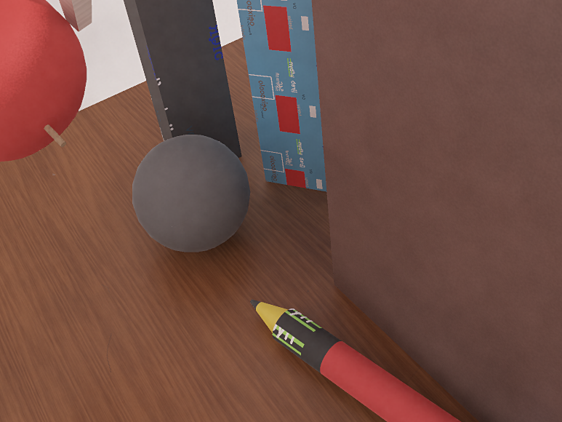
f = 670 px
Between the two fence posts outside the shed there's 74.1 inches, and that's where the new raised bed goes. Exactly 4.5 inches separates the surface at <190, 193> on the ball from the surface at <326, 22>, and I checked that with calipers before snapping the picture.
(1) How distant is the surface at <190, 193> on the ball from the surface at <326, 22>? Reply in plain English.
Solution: As the crow flies, the surface at <190, 193> on the ball to the surface at <326, 22> is 4.5 inches.
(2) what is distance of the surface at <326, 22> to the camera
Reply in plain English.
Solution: The depth of the surface at <326, 22> is 8.4 inches.
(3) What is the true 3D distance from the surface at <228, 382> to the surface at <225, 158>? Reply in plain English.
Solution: The 3D distance between the surface at <228, 382> and the surface at <225, 158> comes to 3.9 inches.
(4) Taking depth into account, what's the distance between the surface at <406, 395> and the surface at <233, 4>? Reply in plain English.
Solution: In the real scene, the surface at <406, 395> and the surface at <233, 4> are separated by 58.4 inches, point to point.
